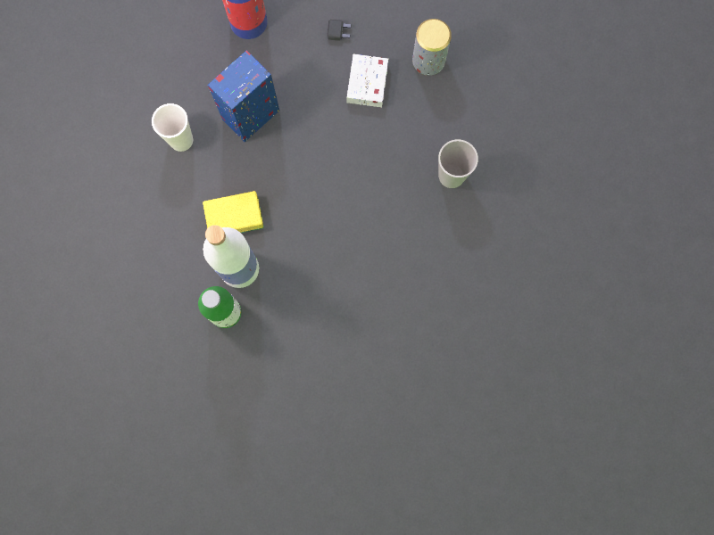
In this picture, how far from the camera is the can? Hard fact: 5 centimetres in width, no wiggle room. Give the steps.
Physical size = 5.0 cm (given)
Endpoints: (415, 43), (447, 51)
Size in the image = √((447 - 415)² + (51 - 43)²) = 33 px
Focal length ≈ 880 px
Distance from the camera = focal length · physical size / size in the image = 880 · 5.0 / 33 = 133.3 cm
